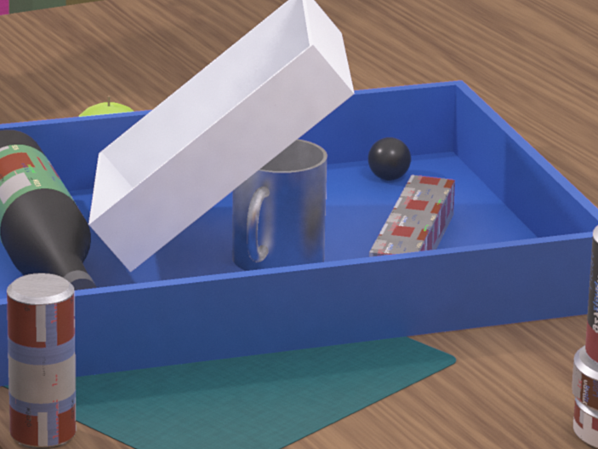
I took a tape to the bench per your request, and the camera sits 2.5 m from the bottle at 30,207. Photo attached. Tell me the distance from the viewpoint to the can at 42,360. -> 2.21 m
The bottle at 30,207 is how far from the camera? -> 2.5 m
